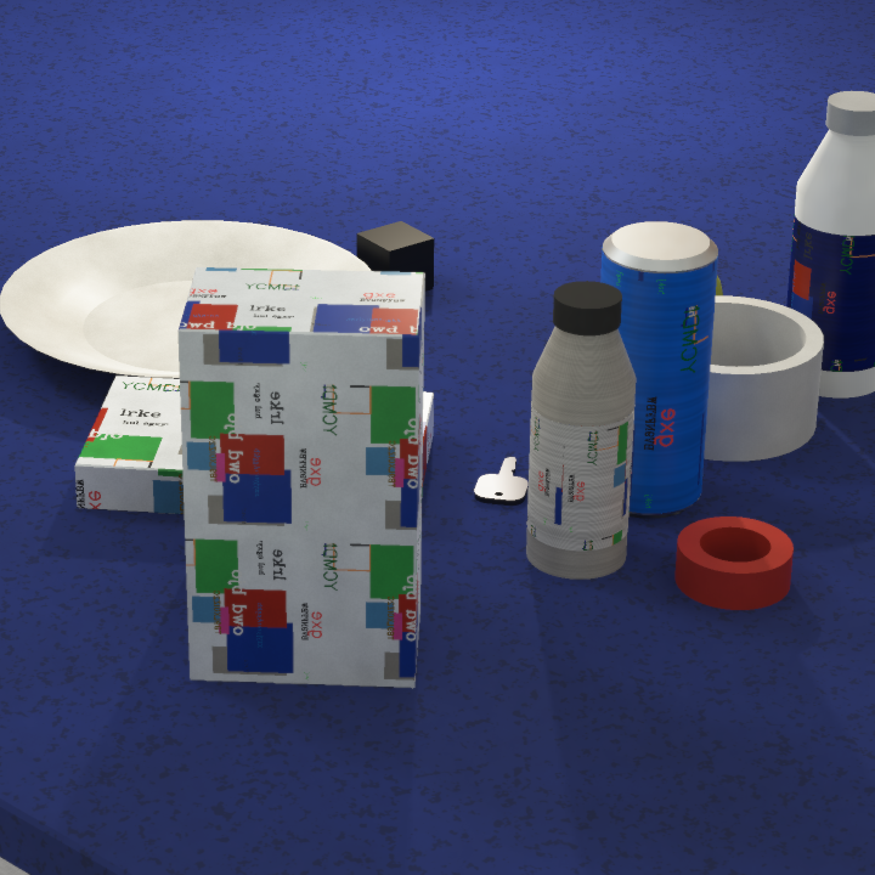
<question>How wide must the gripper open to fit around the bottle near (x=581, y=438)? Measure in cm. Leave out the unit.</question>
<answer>4.5</answer>
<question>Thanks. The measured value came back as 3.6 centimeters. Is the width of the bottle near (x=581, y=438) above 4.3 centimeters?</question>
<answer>No.</answer>
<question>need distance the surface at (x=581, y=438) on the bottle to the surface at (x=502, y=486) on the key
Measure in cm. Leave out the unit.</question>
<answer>8.9</answer>
